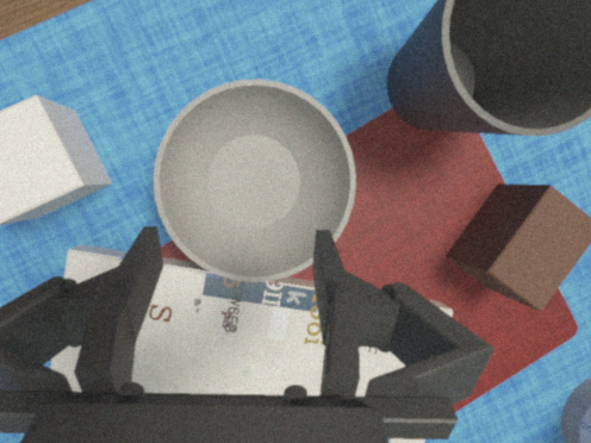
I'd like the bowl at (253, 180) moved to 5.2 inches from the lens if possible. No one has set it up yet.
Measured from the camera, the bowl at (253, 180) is 9.3 inches away.
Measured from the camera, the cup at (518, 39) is 8.5 inches away.
